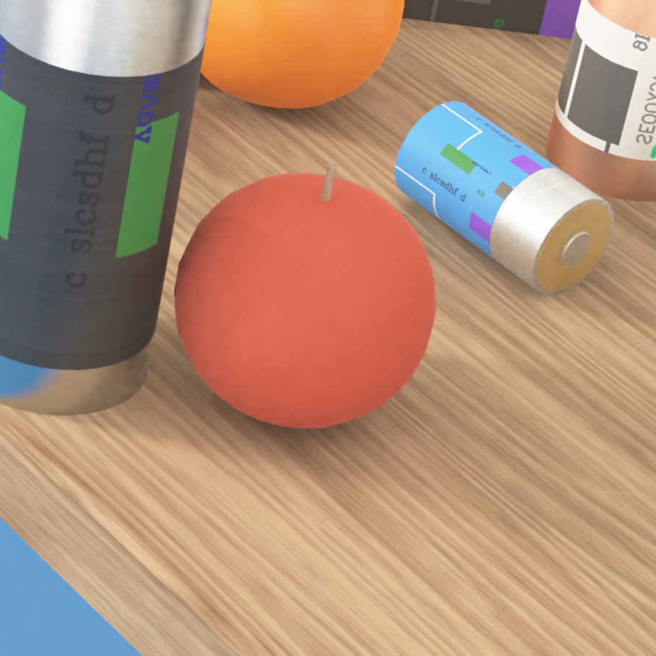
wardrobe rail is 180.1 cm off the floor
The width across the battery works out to 3.2 cm.
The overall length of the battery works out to 6.8 cm.
